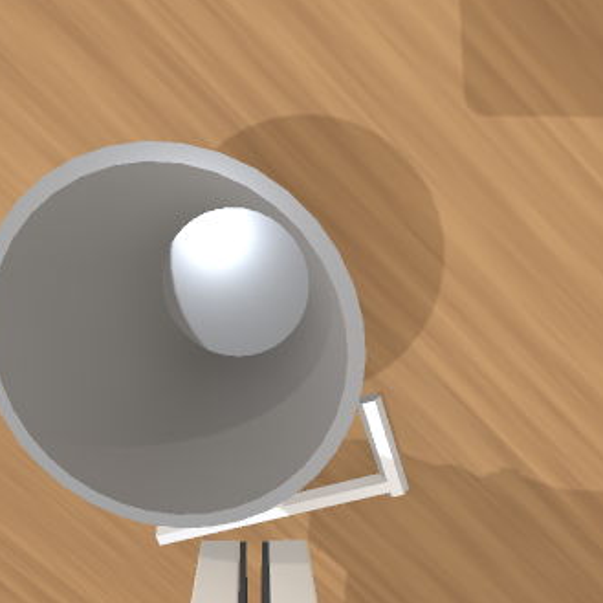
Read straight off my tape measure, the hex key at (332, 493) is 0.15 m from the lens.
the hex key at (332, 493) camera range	0.15 m.
